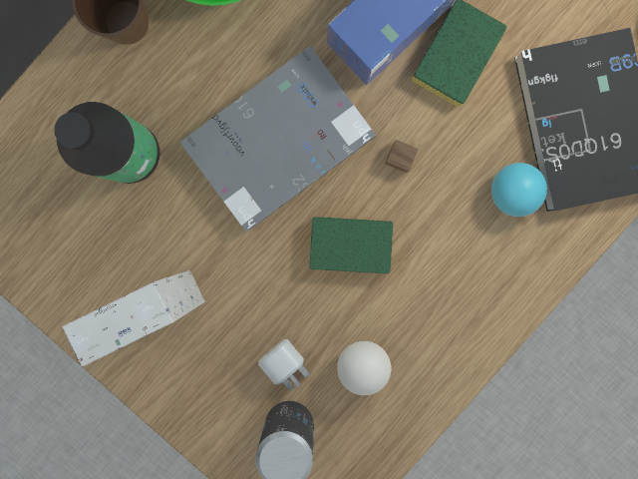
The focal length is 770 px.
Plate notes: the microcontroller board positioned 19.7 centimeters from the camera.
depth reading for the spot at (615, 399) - 176.4 centimeters
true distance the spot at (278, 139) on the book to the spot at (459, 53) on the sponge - 21 centimeters
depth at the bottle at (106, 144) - 67.8 centimeters
